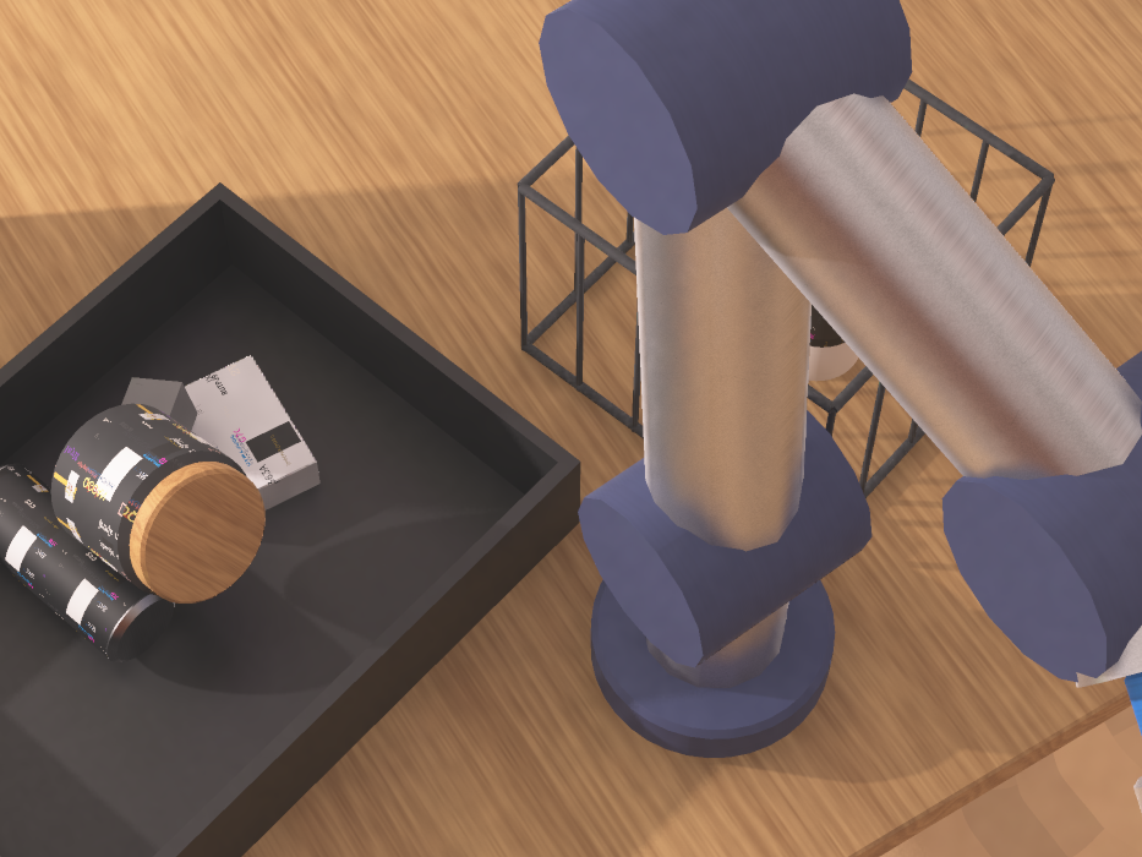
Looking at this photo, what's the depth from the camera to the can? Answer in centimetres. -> 156
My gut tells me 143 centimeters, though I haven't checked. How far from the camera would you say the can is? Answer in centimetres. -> 156
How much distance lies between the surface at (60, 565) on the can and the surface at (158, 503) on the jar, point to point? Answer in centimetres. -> 12
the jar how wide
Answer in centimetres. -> 9
